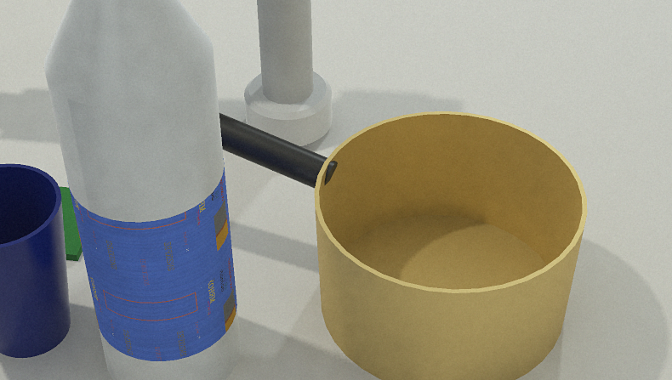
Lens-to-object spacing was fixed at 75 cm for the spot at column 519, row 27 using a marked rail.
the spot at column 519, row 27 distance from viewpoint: 75 cm
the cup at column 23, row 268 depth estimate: 50.6 cm
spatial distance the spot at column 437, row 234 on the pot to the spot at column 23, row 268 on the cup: 21.1 cm
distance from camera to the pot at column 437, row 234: 60.5 cm
